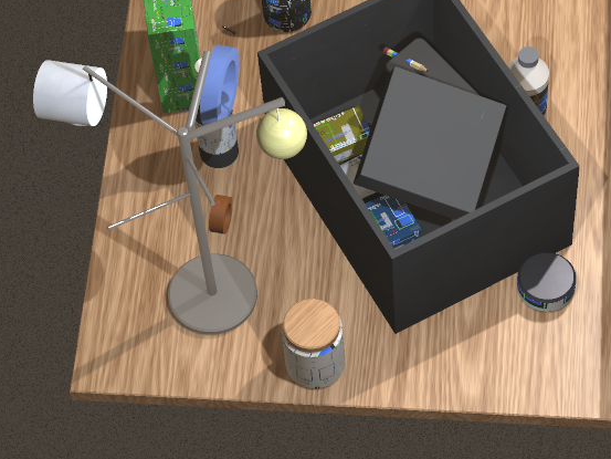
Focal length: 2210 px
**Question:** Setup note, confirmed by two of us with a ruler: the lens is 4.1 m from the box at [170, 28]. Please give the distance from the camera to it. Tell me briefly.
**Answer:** Using the given value, 4.1 m.

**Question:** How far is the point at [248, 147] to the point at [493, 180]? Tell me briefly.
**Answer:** 0.48 m

